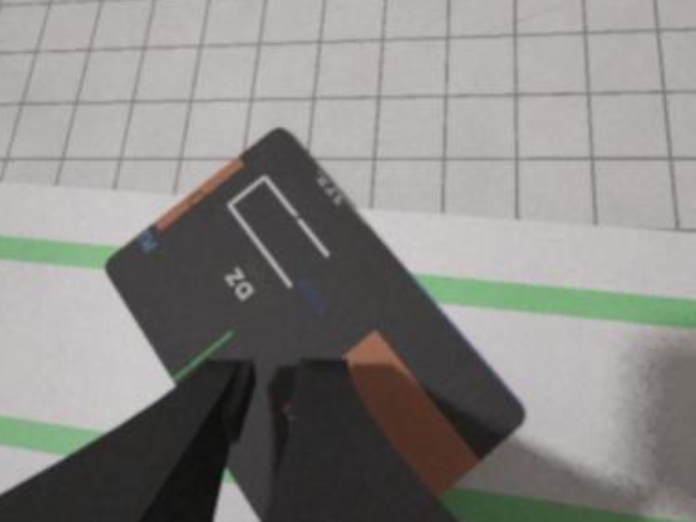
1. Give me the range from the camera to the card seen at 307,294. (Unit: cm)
11.5 cm
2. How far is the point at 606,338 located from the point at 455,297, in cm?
3.1 cm
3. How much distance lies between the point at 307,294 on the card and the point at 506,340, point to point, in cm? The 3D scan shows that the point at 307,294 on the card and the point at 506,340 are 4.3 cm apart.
4.3 cm
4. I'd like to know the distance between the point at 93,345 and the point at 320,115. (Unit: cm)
7.4 cm
